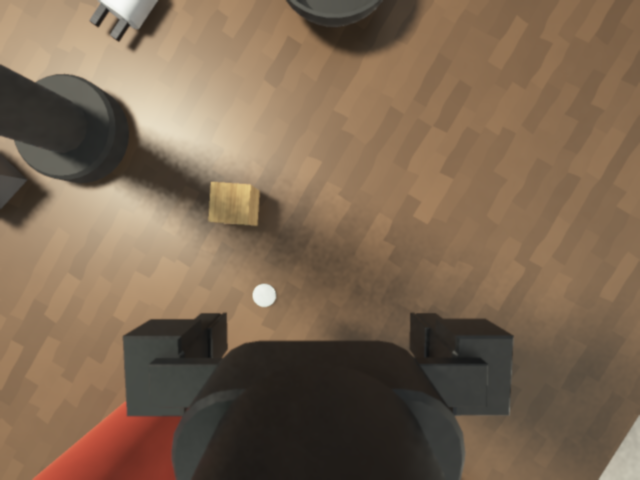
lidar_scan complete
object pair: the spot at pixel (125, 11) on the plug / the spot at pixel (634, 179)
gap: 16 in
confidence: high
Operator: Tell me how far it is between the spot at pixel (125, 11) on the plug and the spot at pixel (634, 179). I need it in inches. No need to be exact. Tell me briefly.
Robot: 16 in, going by the figure you gave.
